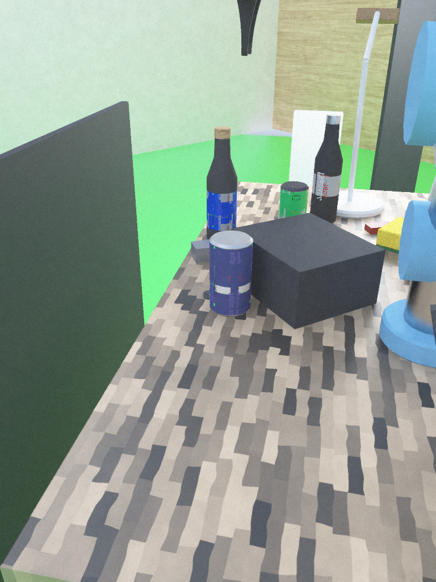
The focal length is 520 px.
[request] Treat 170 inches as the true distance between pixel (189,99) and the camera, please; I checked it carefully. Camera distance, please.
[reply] 170 inches
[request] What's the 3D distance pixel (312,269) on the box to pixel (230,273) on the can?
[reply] approx. 4.3 inches
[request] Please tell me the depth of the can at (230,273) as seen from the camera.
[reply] approx. 27.7 inches
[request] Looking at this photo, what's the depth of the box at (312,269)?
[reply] approx. 26.8 inches
